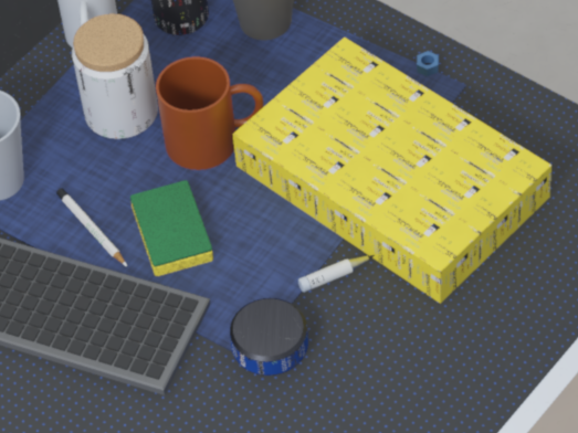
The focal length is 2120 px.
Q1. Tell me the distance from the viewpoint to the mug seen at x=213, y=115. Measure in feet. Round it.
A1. 8 feet.

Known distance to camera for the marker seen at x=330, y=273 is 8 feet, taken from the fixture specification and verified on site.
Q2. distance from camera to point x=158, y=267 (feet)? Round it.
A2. 8 feet.

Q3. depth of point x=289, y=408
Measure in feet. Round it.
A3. 8 feet.

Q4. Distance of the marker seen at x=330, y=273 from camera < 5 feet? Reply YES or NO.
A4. NO.

